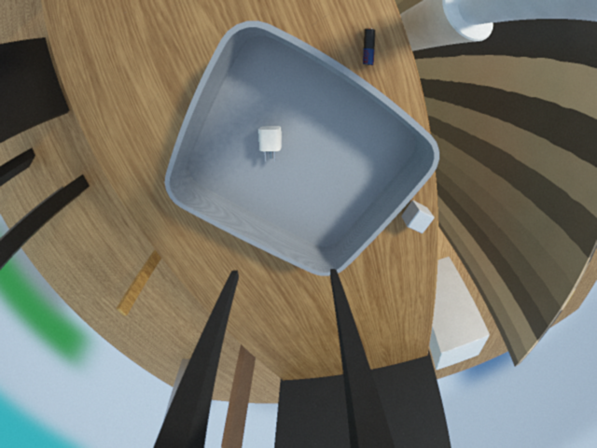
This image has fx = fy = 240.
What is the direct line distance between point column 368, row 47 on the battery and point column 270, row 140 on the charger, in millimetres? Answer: Somewhere around 178 millimetres.
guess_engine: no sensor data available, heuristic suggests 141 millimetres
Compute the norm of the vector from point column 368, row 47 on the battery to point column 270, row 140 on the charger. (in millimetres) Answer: That's roughly 178 millimetres.
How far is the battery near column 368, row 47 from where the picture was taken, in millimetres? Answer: 237 millimetres, roughly.
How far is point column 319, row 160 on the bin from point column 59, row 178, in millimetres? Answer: approx 2293 millimetres
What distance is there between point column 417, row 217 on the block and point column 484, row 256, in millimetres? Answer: roughly 650 millimetres
